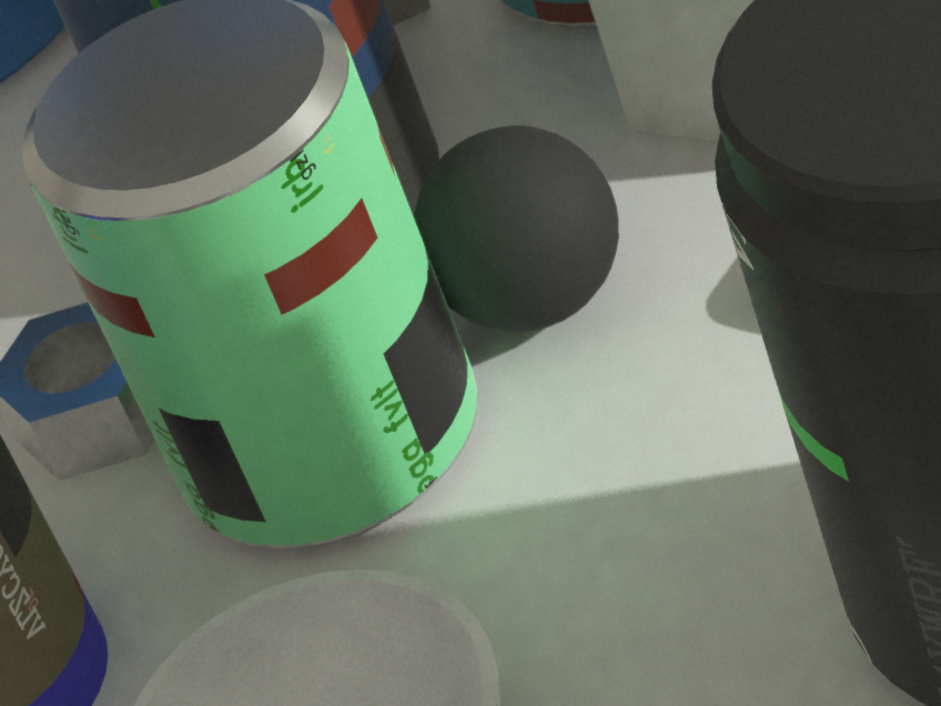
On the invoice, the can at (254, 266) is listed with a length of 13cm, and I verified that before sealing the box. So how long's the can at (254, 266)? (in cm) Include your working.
Actual size = 13.0 cm (as stated)
There's nothing to calculate: the length is 13.0 cm.
